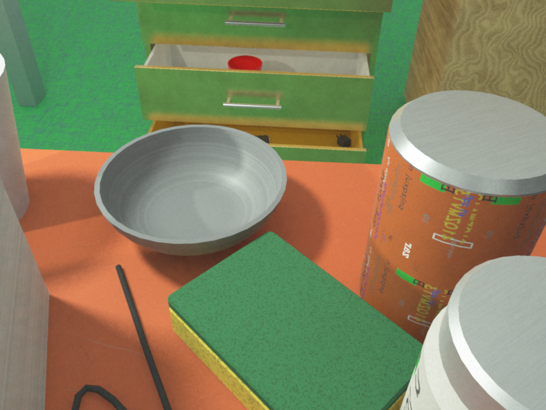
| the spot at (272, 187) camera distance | 32.4cm |
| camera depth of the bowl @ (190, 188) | 34.7cm |
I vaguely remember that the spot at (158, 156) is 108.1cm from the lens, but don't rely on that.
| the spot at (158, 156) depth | 34.8cm |
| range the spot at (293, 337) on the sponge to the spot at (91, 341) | 10.5cm |
